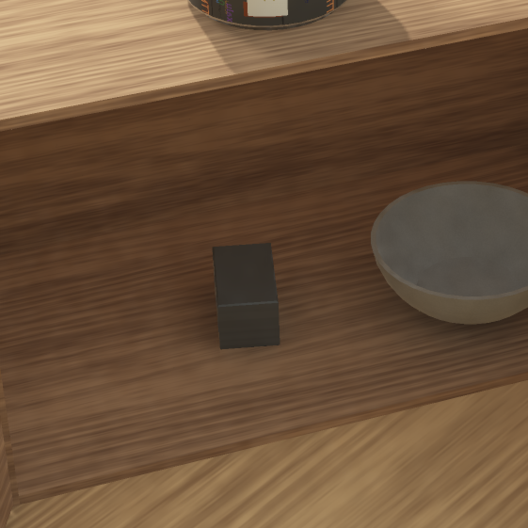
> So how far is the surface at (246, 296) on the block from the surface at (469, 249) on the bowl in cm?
15cm
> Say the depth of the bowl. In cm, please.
123cm
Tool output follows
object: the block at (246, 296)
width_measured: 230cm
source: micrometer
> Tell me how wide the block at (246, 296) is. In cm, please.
That 230cm doesn't fit this picture. I'd estimate 3.4cm.
